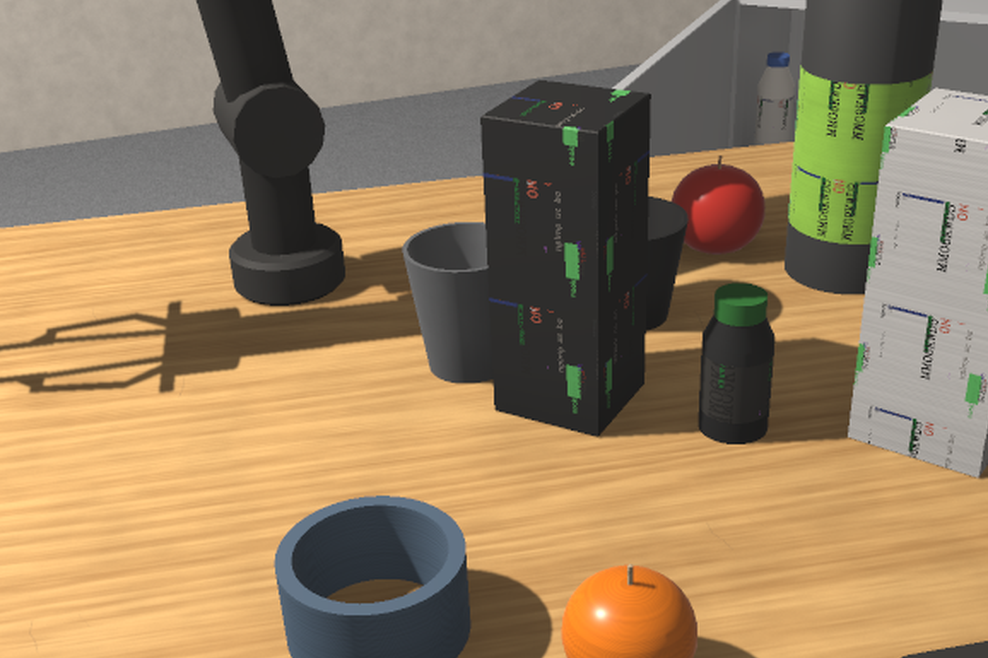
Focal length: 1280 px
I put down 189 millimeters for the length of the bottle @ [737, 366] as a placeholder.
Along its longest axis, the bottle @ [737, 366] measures 96 millimeters.
